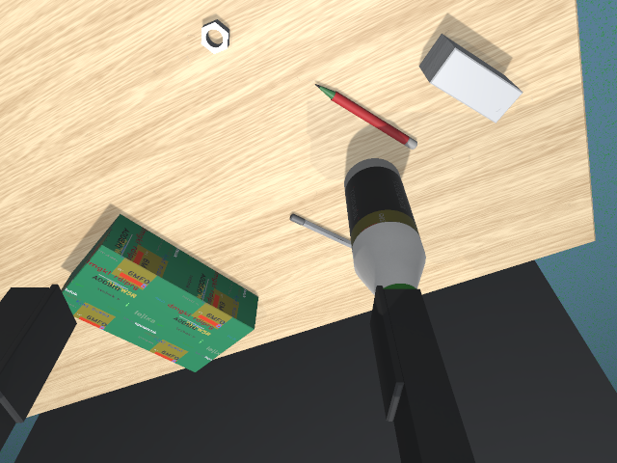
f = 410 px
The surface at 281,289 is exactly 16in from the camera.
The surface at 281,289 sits 16in from the camera.
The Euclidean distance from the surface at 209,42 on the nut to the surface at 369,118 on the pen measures 4.5in.
